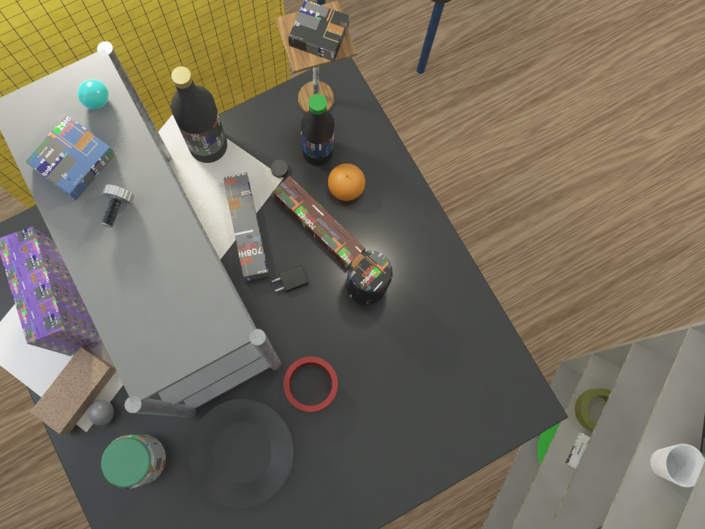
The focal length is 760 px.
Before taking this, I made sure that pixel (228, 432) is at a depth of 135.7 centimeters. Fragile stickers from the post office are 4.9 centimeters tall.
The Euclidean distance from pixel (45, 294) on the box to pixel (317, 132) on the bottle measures 52.5 centimeters.
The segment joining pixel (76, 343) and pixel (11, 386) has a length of 111.5 centimeters.
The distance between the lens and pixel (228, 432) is 135.7 centimeters.
